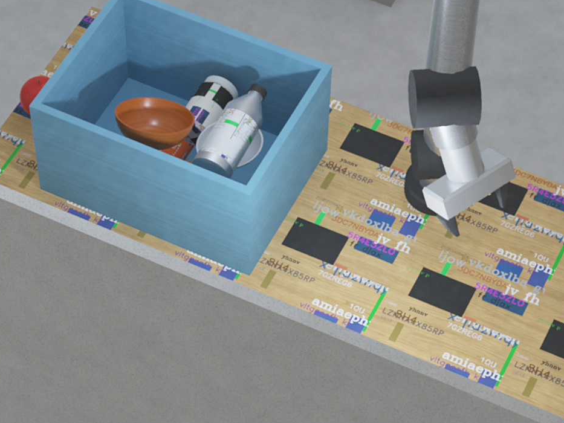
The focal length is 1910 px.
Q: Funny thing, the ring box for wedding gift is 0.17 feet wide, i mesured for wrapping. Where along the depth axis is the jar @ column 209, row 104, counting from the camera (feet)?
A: Roughly 10.5 feet.
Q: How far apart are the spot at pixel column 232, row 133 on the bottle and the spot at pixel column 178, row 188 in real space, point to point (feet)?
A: Roughly 0.4 feet.
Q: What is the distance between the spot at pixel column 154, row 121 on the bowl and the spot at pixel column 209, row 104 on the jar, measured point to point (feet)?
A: Roughly 0.3 feet.
